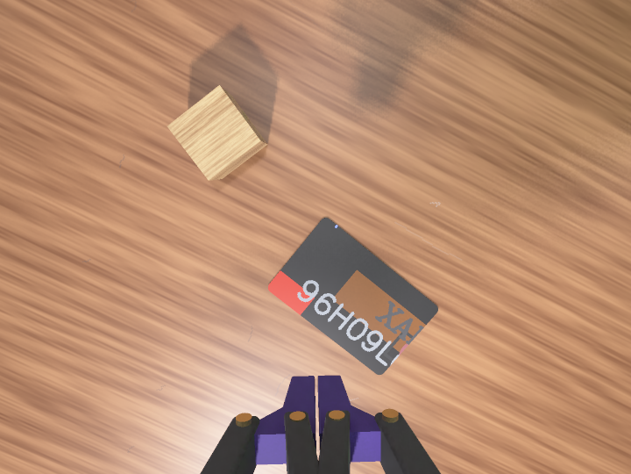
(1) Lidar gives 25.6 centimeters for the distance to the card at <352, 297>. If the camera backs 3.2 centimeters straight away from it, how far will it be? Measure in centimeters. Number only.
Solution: 28.8
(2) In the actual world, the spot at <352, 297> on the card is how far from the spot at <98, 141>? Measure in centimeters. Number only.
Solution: 16.5
